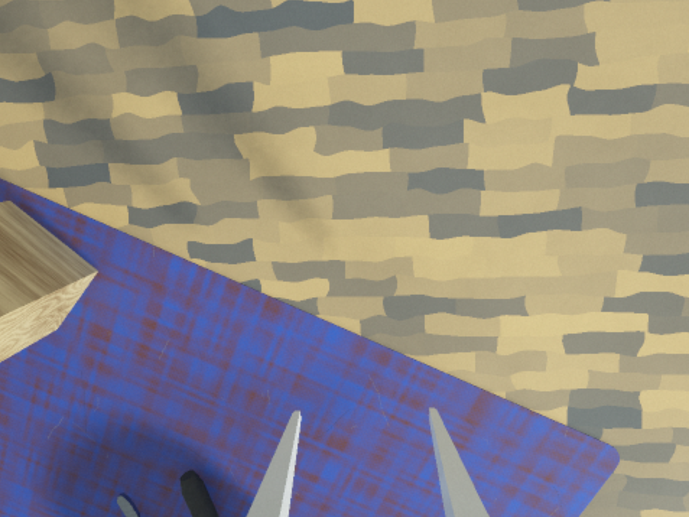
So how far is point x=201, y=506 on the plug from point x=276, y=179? Approx. 0.16 m.
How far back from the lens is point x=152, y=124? Approx. 0.173 m.
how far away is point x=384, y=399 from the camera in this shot Approx. 0.193 m.
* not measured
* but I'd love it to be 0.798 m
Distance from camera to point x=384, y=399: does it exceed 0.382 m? No.
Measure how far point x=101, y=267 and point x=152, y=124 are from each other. Approx. 0.067 m.
